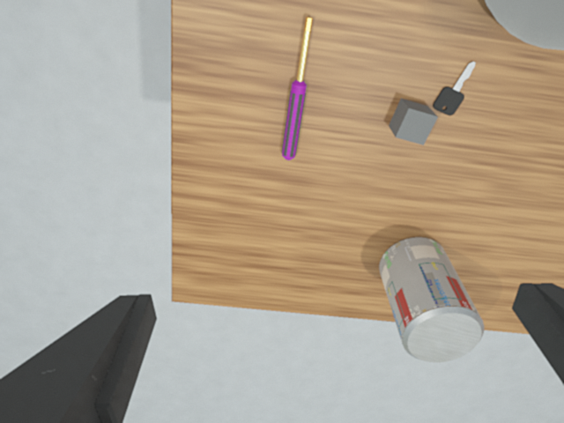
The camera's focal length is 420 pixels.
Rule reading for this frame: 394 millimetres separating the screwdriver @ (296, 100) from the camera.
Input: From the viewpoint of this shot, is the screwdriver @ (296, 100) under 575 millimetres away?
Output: yes
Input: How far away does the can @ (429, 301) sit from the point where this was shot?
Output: 410 millimetres
